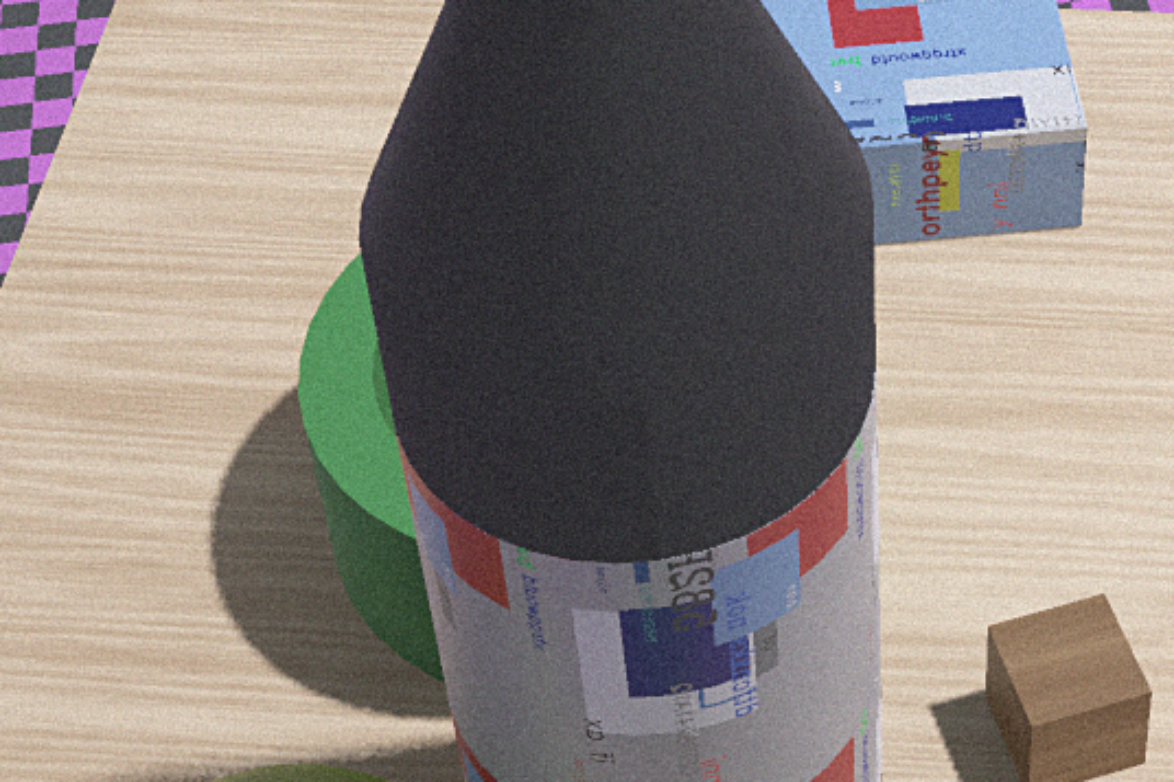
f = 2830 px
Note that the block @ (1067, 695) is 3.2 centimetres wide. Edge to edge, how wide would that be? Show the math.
Actual size ≈ 3.2 cm (your figure)
No estimate is needed, so the answer is 3.2 cm.
